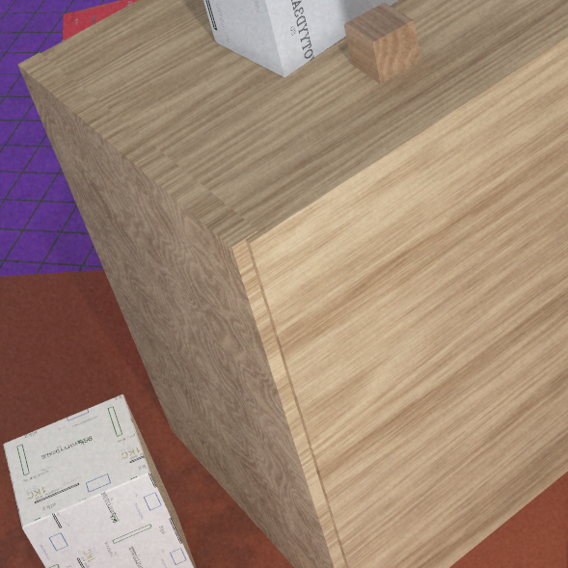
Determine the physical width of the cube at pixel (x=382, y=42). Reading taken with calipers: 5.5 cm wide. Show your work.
Physical span = 5.5 cm (your figure)
No estimate is needed, so the answer is 5.5 cm.
